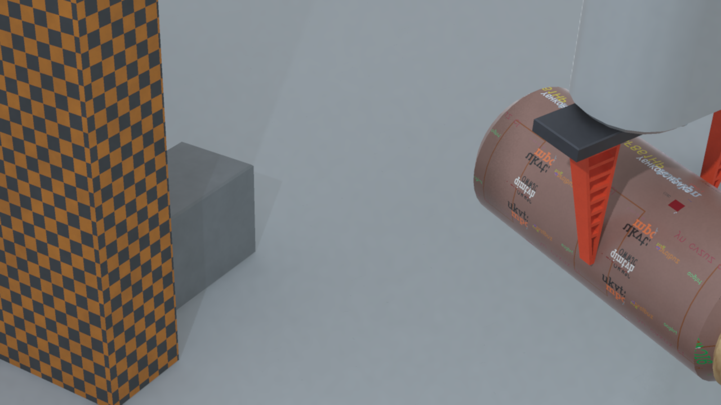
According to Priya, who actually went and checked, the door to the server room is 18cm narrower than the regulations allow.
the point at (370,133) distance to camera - 315cm.
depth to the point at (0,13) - 194cm.
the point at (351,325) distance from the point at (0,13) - 89cm.
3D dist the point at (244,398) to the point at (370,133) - 105cm.
